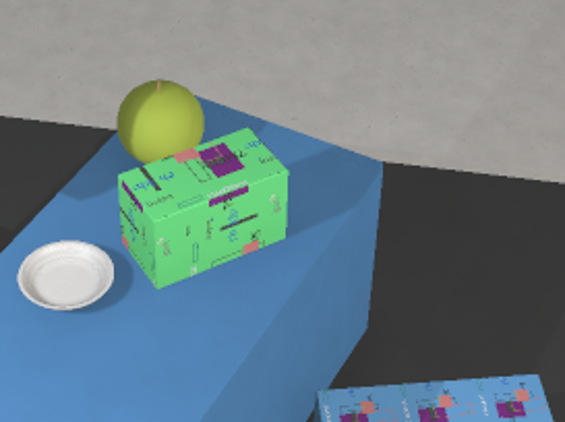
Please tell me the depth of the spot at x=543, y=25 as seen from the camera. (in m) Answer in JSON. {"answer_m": 3.48}
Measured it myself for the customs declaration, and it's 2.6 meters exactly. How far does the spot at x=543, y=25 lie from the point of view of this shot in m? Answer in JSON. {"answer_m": 2.6}
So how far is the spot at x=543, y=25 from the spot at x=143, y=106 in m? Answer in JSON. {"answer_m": 1.75}
